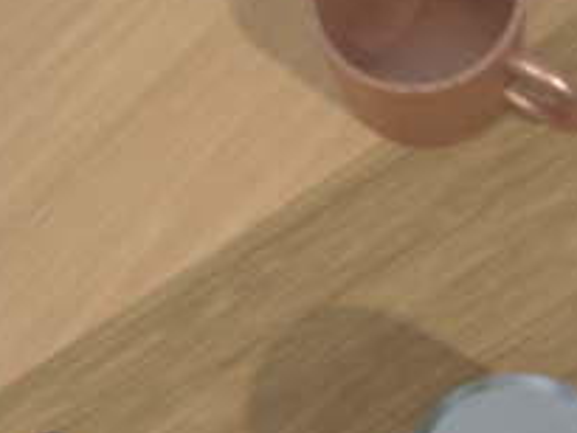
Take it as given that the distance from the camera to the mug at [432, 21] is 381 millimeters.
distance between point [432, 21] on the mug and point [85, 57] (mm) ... 114
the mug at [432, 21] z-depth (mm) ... 381
